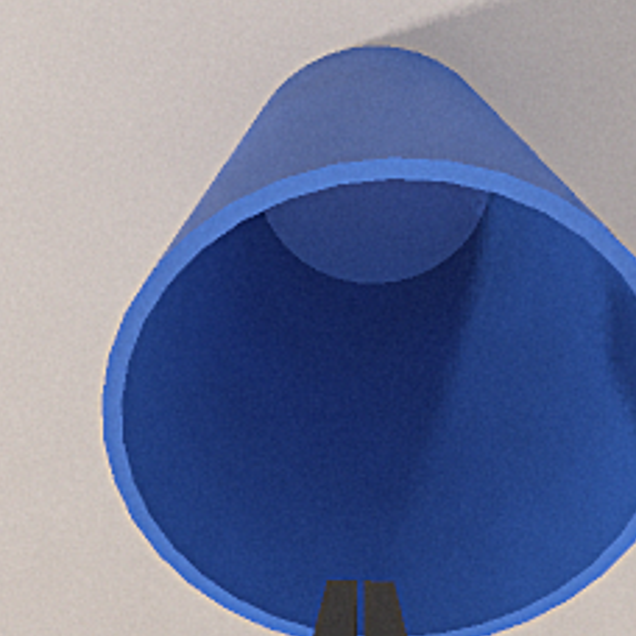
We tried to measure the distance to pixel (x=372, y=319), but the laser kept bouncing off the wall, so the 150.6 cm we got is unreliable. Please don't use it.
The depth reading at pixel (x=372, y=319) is 26.5 cm.
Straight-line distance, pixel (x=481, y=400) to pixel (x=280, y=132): 7.7 cm.
